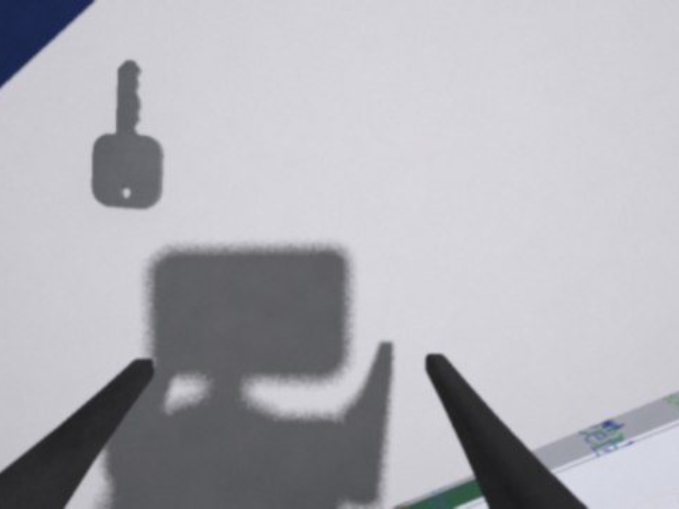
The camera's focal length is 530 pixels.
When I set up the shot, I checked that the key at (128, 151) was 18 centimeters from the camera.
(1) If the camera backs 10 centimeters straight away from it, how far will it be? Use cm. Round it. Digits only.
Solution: 28
